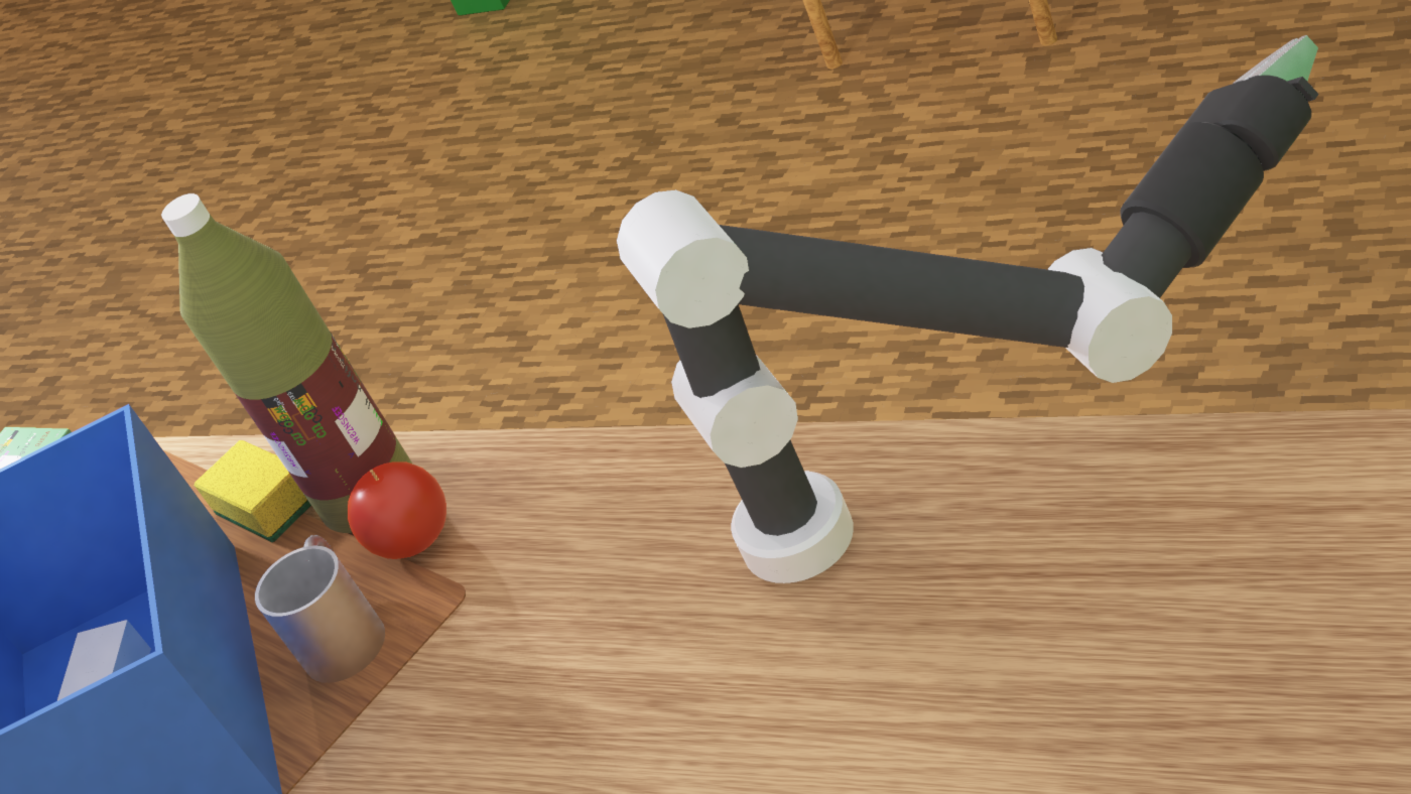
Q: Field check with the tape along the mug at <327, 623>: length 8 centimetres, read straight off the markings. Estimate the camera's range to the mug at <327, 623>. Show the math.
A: True size: about 8.0 cm (as stated)
Opposite edges: (280, 558), (362, 669)
Apparent size = sqrt((362 - 280)^2 + (669 - 558)^2) = 138 px
Focal length: about 1940 px
Depth = focal length * true size / apparent size = 1940 * 8.0 / 138 = 112.5 cm
